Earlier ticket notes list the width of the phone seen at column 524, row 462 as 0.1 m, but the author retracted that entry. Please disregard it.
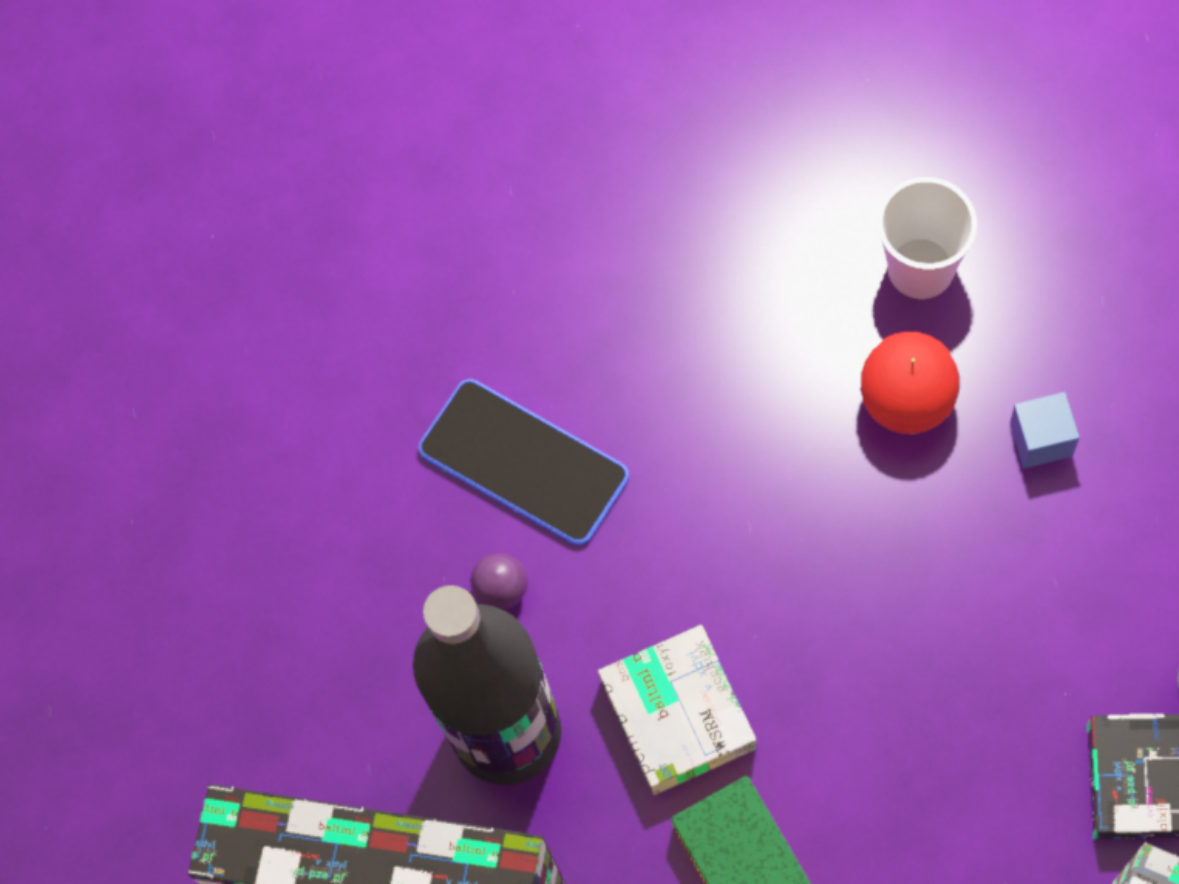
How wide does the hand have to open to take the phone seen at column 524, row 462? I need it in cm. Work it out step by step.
Distance ≈ 170.0 cm
Edges: (501, 501), (546, 422)
Size in the image = √((546 - 501)² + (501 - 422)²) = 91 px
Focal length ≈ 2370 px
True size = distance × size in the image / focal length = 170.0 × 91 / 2370 = 6.5 cm
